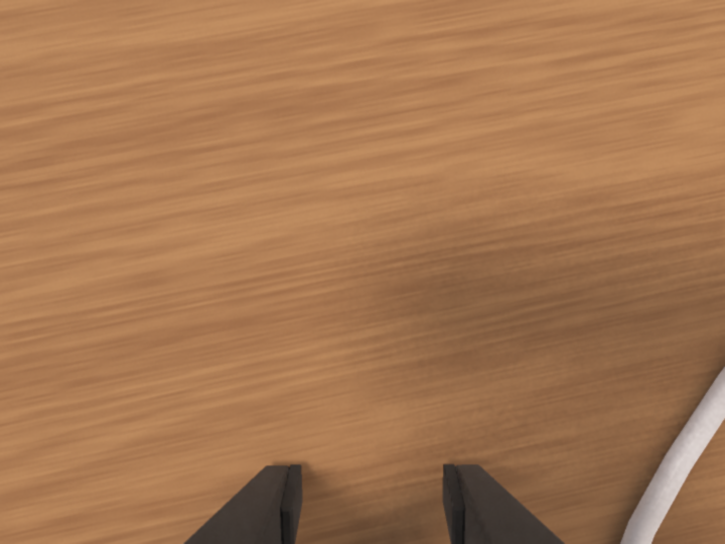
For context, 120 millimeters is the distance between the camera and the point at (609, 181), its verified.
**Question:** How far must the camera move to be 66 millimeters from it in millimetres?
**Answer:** 54 millimeters

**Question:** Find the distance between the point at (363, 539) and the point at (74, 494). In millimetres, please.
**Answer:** roughly 51 millimeters

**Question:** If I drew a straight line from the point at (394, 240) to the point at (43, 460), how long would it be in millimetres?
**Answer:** roughly 72 millimeters

